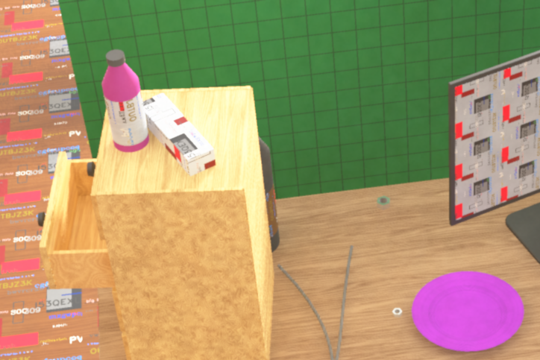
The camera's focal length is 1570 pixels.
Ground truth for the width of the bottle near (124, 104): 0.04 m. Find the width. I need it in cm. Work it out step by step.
Real size ≈ 4.0 cm (given)
No estimate is needed, so the answer is 4.0 cm.
